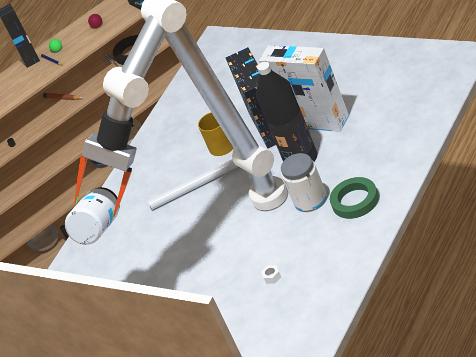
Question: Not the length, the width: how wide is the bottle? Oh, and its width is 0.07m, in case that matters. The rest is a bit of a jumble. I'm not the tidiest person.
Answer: 0.07m

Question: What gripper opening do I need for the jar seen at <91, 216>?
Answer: 0.07m

